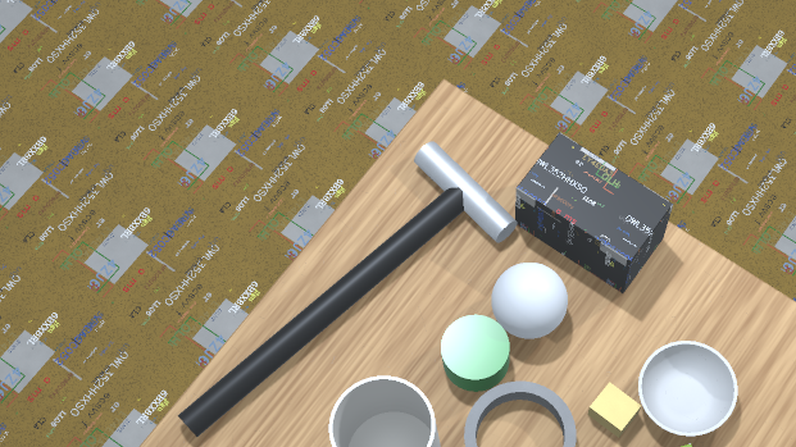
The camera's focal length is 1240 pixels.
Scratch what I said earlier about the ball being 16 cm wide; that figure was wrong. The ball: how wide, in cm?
6.3

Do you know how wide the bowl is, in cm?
8.5

